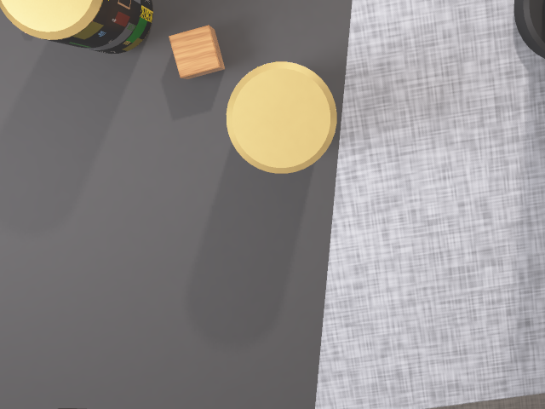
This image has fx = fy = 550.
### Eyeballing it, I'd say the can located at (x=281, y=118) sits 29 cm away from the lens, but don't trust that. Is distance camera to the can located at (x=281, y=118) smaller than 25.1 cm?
No.

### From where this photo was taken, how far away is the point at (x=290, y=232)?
The point at (x=290, y=232) sits about 46.5 cm away.

